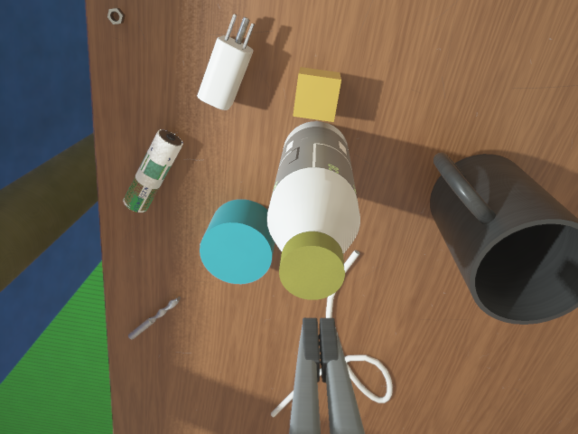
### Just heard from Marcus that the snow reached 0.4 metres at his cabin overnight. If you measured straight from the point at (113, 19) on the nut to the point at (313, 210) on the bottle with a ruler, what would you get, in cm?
21.1

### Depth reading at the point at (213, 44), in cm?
30.4

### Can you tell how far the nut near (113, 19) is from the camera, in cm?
29.8

